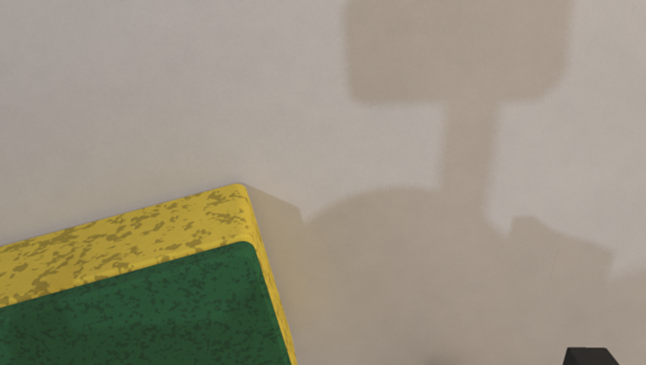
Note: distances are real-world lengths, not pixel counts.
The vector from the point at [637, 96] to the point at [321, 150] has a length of 100 mm.
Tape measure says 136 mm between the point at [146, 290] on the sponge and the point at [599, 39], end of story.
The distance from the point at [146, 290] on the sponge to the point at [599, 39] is 136 mm.
